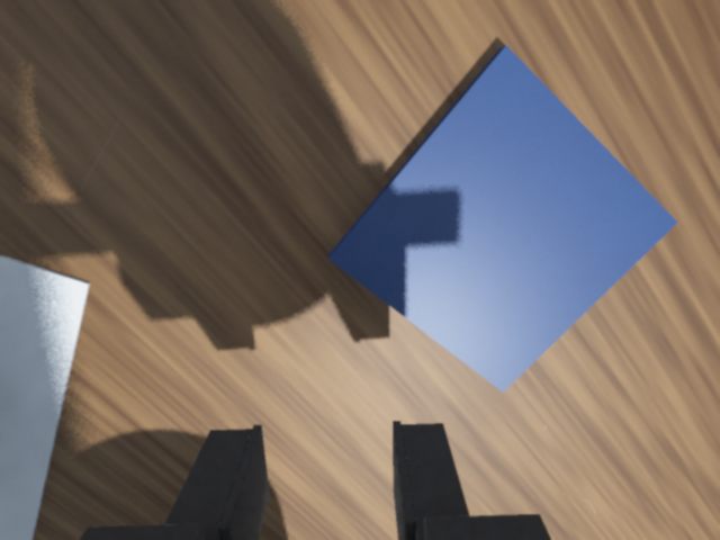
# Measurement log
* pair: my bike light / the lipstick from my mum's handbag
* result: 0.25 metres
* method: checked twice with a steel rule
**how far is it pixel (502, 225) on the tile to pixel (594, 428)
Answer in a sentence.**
The segment joining pixel (502, 225) on the tile and pixel (594, 428) has a length of 0.092 metres.

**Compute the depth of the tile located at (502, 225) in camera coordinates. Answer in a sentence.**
Relative to the camera, the tile located at (502, 225) sits at a depth of 0.136 metres.

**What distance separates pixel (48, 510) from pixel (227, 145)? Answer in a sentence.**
Measured in 3D, the distance from pixel (48, 510) to pixel (227, 145) is 0.154 metres.

